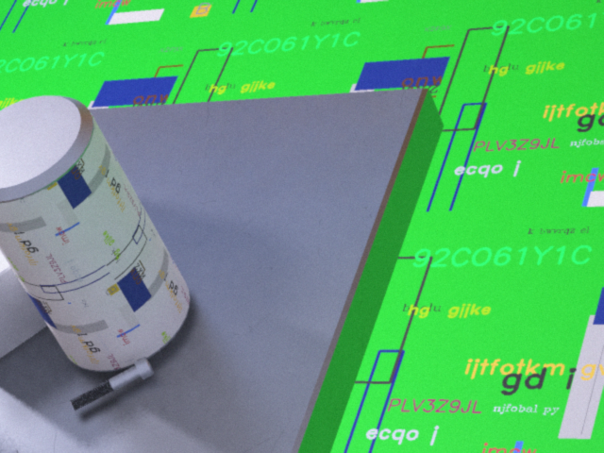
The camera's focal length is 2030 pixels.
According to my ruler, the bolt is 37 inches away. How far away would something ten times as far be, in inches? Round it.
370 inches
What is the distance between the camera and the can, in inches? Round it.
35 inches
